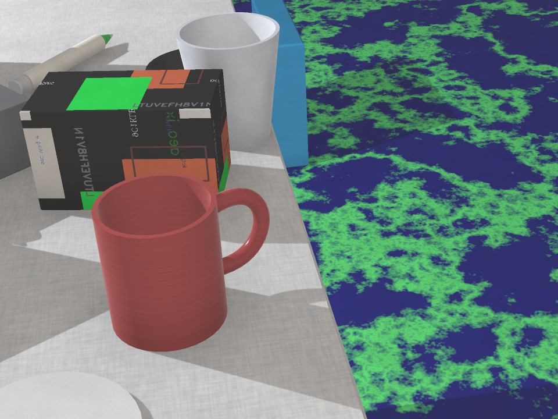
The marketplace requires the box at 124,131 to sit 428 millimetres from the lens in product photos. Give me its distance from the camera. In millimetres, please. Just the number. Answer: 590
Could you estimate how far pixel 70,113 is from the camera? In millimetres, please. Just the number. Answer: 586
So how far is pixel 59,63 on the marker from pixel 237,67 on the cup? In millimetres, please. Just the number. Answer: 252
